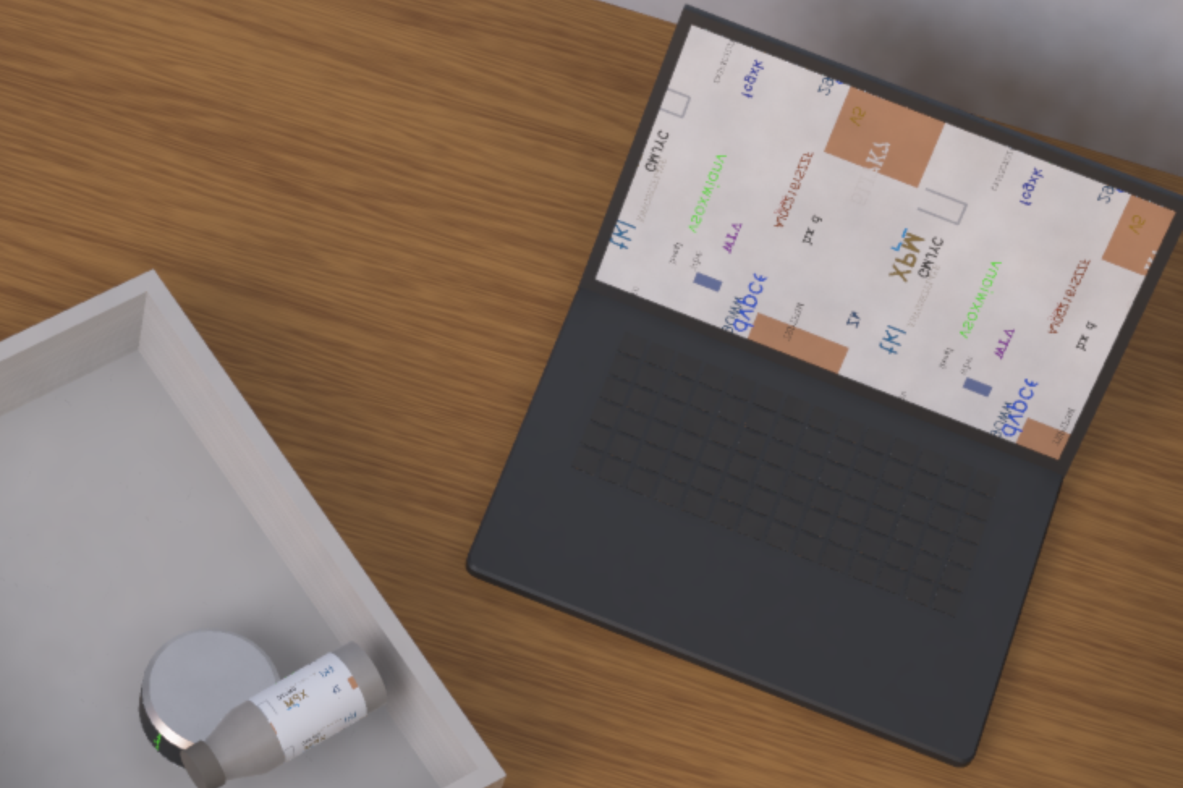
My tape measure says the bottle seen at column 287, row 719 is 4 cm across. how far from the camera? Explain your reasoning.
True size ≈ 4.0 cm (given)
Edge pixels: (264, 690), (300, 752)
Apparent size = sqrt((300 - 264)^2 + (752 - 690)^2) = 72 px
Focal length ≈ 3680 px
Depth = focal length * true size / apparent size = 3680 * 4.0 / 72 = 204.4 cm
